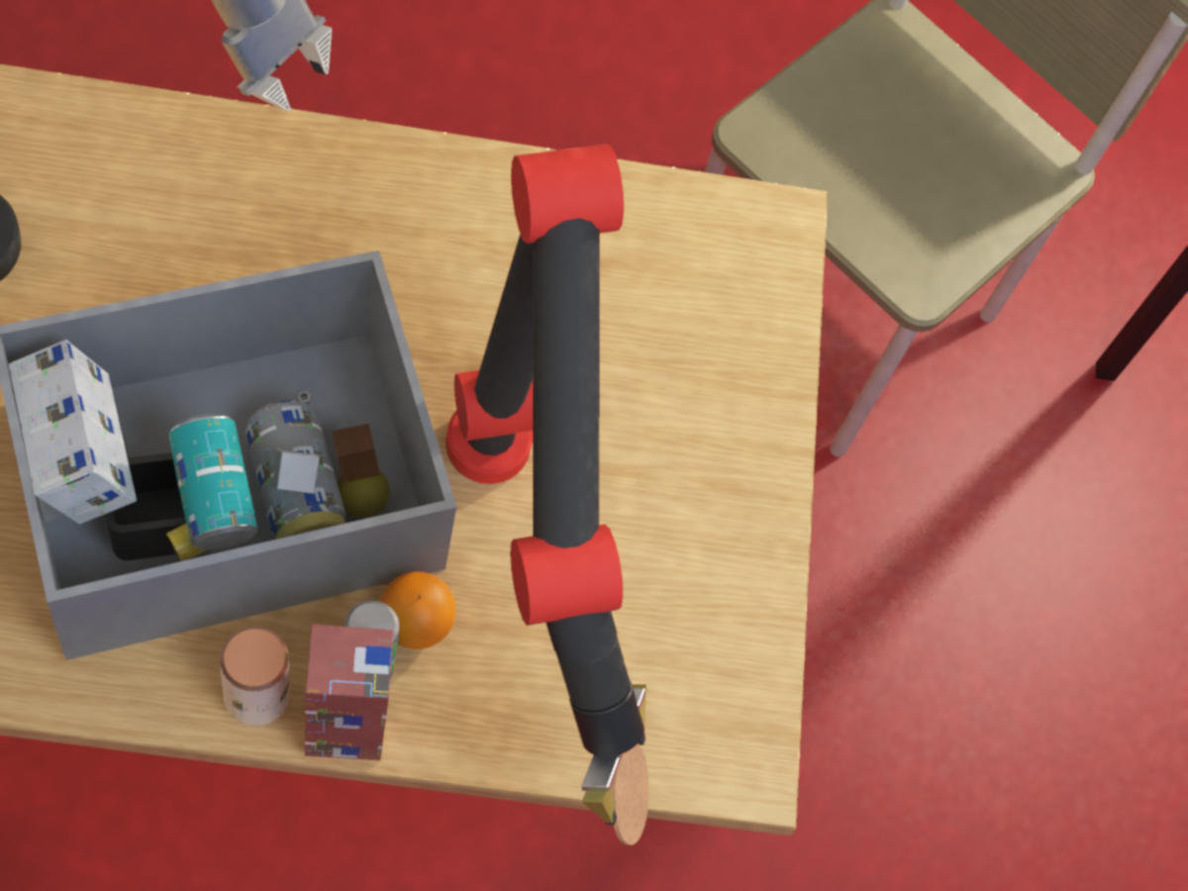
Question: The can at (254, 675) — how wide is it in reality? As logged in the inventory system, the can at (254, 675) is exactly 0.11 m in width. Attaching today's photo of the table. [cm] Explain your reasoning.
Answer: Physical size ≈ 11.0 cm, as given
No estimate is needed, so the answer is 11.0 cm.
